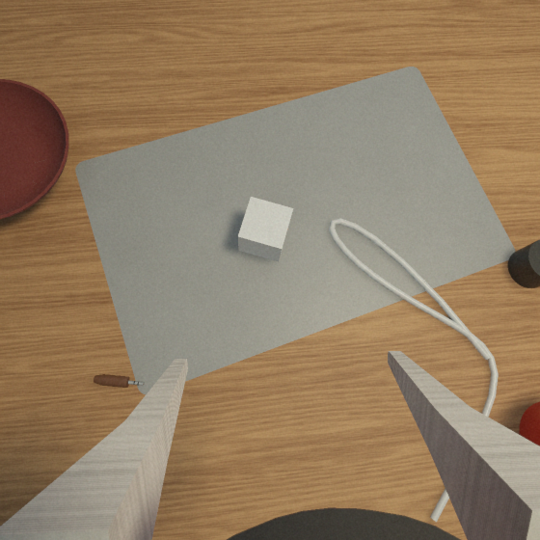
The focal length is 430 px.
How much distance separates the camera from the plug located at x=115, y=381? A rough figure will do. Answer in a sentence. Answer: The camera depth at the plug located at x=115, y=381 is 15 inches.
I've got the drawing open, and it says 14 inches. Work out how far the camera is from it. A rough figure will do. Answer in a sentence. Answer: The plug located at x=115, y=381 has a depth from the camera of 14 inches.
